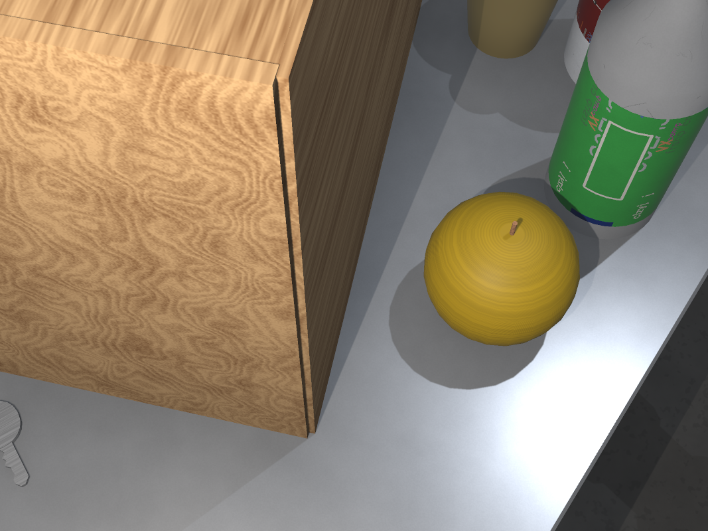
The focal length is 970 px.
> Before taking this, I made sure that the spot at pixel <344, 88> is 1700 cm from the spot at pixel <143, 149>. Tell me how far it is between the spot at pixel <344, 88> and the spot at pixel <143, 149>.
1700 cm can't be right. It looks like about 10 cm.
